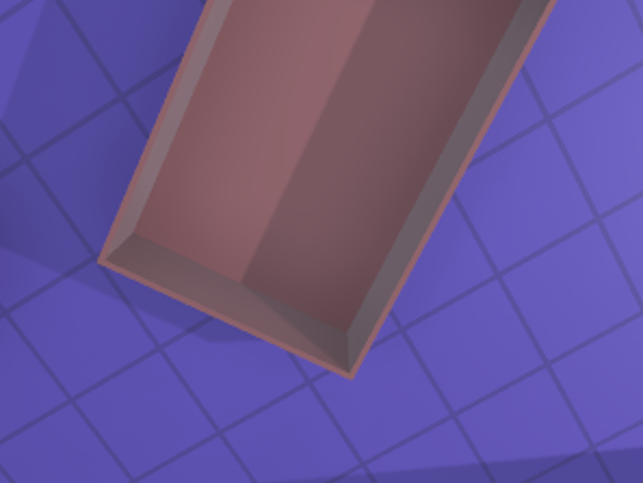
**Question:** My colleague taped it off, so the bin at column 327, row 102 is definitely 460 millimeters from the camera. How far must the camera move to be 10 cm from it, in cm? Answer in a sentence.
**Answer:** That would be 36 cm.

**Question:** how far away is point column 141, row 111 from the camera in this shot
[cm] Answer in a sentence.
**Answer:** The range from the camera to point column 141, row 111 is 46.5 cm.

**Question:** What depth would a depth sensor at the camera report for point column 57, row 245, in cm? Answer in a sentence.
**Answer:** Seen from the camera, point column 57, row 245 lies at a depth of 48 cm.

